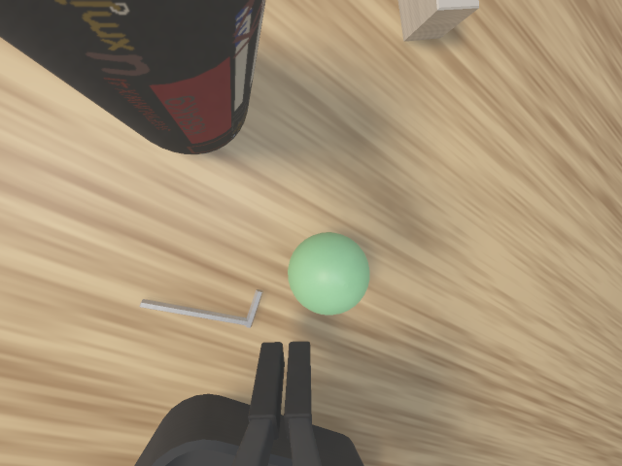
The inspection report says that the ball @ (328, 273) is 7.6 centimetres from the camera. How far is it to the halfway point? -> 3.8 centimetres.
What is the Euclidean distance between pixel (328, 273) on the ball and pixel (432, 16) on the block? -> Approx. 10.1 centimetres.
